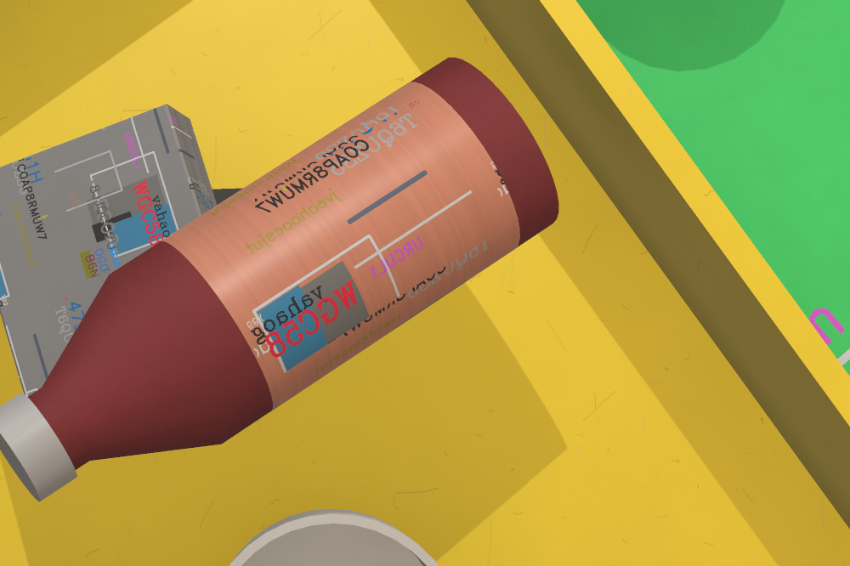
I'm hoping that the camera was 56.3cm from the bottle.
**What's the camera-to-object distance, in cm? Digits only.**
74.3

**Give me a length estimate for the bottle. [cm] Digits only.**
18.3

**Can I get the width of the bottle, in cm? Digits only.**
6

